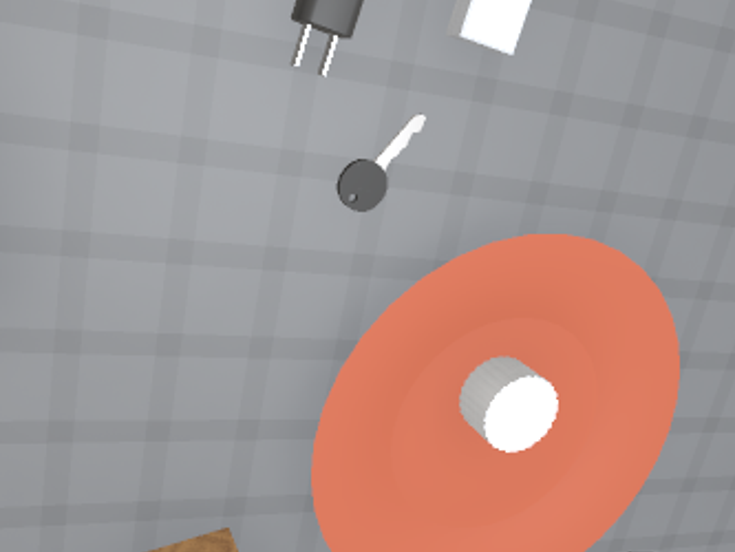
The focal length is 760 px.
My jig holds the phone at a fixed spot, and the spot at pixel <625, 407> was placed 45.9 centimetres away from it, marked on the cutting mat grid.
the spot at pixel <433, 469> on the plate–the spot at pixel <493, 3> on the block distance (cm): 24
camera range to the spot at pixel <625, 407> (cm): 45.9
